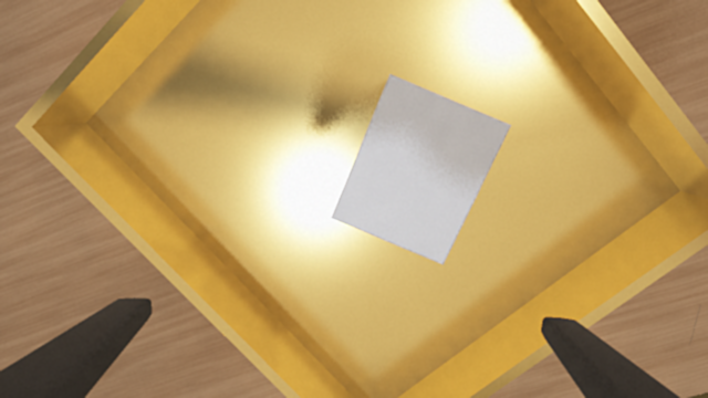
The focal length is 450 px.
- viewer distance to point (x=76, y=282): 11 inches
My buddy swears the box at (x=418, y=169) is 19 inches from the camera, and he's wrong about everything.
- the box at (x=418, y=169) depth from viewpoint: 8 inches
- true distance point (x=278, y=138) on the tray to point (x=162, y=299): 5 inches
